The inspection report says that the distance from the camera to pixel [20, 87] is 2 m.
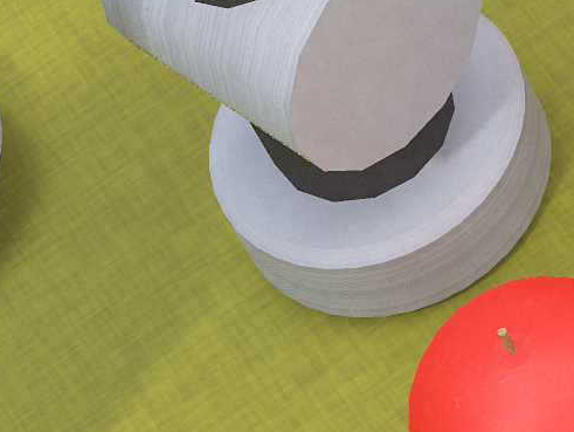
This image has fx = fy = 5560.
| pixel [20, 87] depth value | 2 m |
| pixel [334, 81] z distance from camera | 1.79 m |
